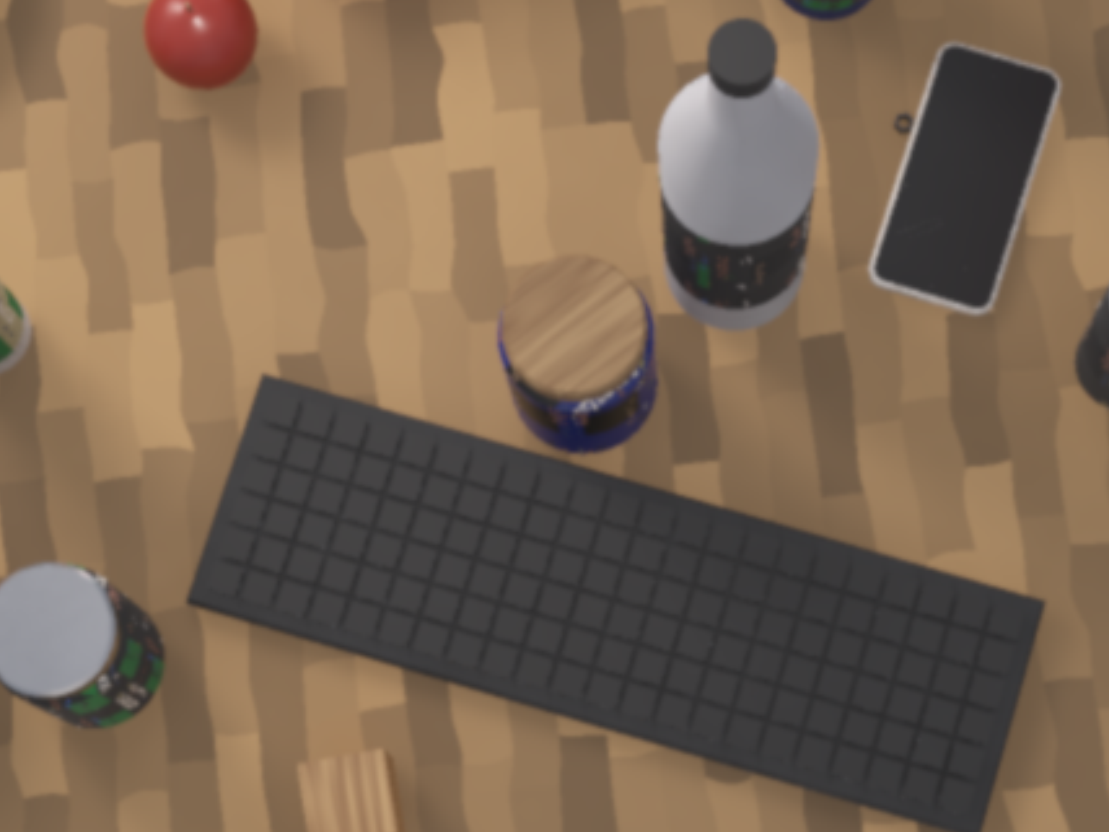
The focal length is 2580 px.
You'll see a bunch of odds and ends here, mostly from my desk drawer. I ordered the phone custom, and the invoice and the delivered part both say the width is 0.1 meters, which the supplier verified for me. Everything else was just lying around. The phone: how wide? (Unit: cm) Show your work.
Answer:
Physical span = 10.0 cm (from the question)
So the width is 10.0 cm.
